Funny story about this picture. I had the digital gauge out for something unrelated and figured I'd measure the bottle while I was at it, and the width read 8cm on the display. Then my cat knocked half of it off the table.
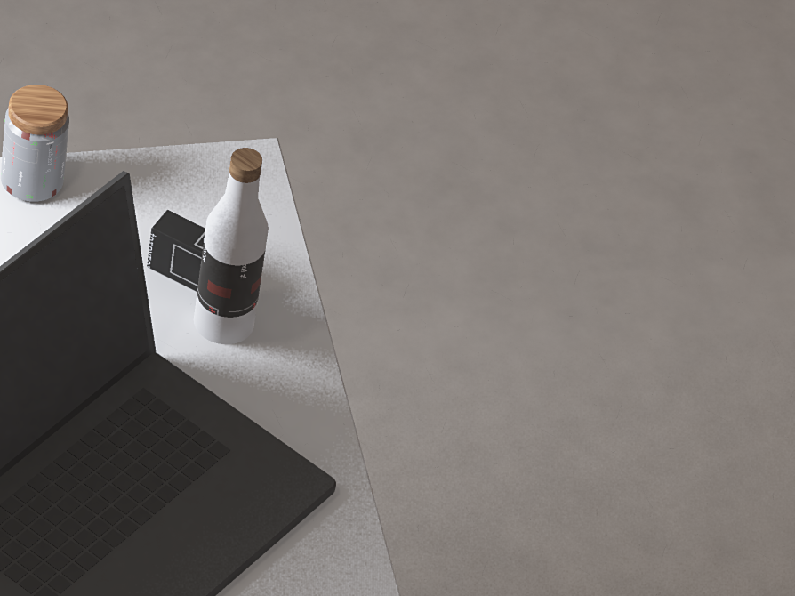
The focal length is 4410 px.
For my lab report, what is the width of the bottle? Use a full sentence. The bottle measures 8cm across.
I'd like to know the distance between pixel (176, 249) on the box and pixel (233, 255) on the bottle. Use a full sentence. Going straight from pixel (176, 249) on the box to pixel (233, 255) on the bottle covers 17cm.
